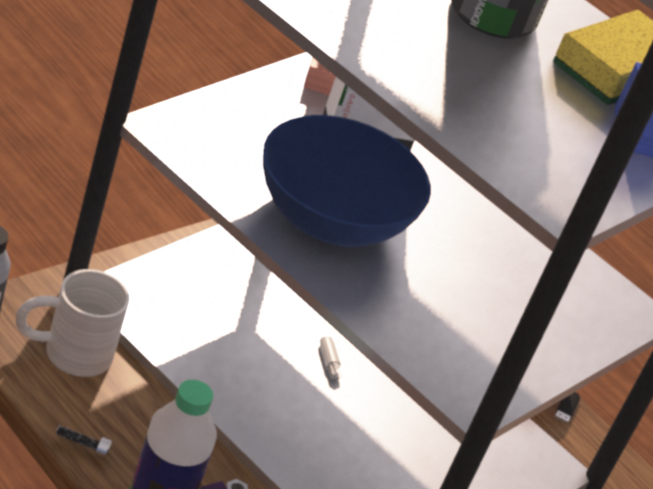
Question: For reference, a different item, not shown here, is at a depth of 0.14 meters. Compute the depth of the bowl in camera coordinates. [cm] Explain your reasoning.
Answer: Physical size ~ 15.1 cm
Edge pixels: (263, 155), (425, 209)
Apparent size = sqrt((425 - 263)**2 + (209 - 155)**2) = 171 px
Focal length ~ 1830 px
Depth = focal length * physical size / apparent size = 1830 * 15.1 / 171 = 161.6 cm
